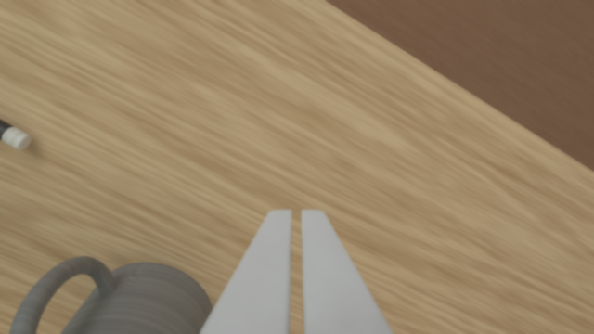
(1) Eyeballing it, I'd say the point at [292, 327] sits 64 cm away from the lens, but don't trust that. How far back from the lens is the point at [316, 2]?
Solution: 20 cm
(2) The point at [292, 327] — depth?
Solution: 27 cm
